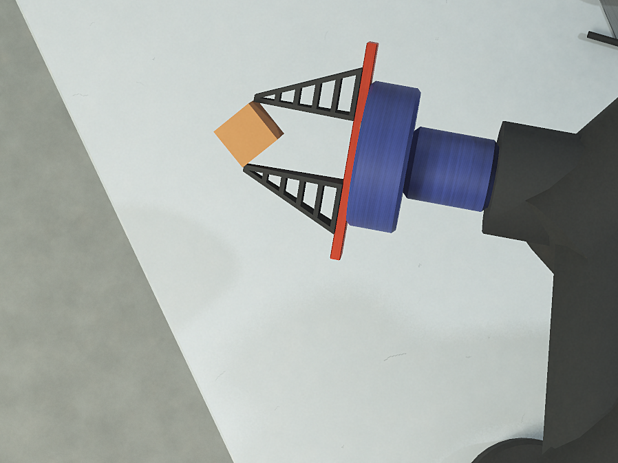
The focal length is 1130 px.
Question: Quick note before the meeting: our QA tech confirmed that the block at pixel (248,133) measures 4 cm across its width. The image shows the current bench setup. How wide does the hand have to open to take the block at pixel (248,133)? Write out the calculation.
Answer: Actual size ≈ 4.0 cm (from the question)
So the width is 4.0 cm.
